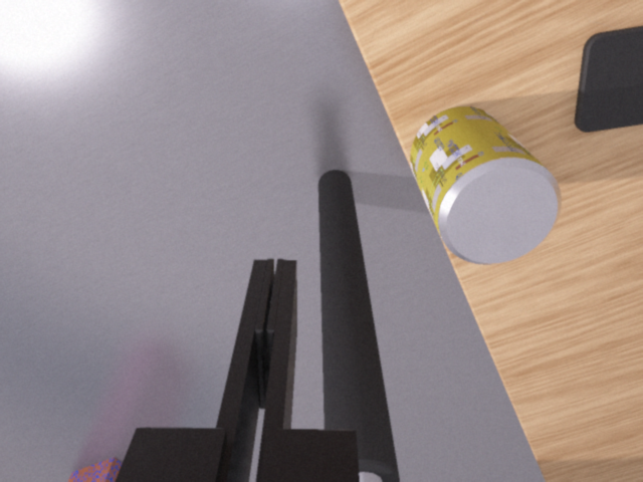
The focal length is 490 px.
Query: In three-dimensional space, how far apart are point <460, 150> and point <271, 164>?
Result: 999 mm.
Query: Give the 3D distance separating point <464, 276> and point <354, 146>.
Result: 844 mm.
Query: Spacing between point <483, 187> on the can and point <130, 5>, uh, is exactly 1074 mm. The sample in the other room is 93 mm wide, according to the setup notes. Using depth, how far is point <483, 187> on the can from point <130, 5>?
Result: 1074 mm.
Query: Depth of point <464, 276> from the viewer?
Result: 460 mm.
